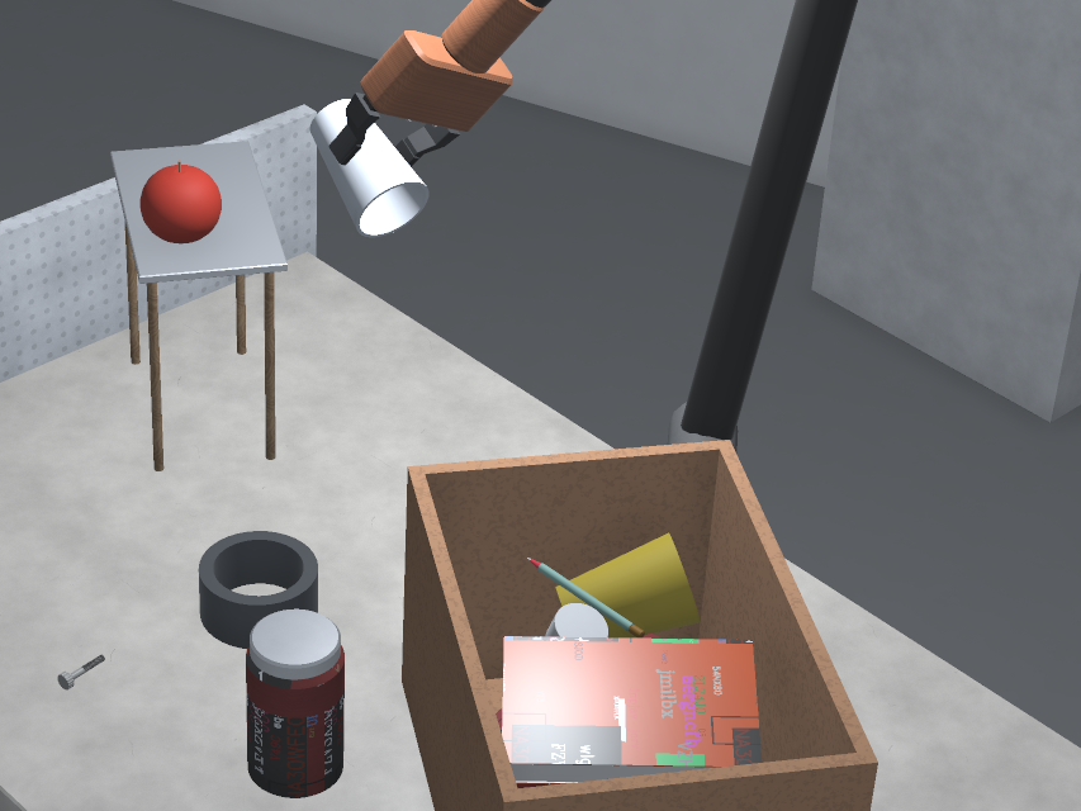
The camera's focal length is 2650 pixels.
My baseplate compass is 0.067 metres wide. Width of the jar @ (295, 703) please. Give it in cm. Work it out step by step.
Distance: about 202.6 cm
Endpoints: (247, 703), (344, 703)
Size in the image = 344 - 247 = 97 px
True size = distance * size in the image / focal length = 202.6 * 97 / 2650 = 7.4 cm
